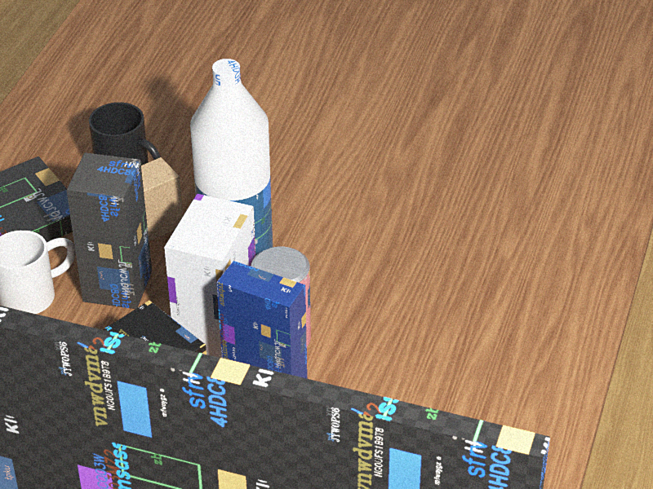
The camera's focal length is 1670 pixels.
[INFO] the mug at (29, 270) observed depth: 1.94 meters
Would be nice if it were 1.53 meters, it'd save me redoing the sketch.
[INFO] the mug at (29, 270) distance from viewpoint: 1.94 meters
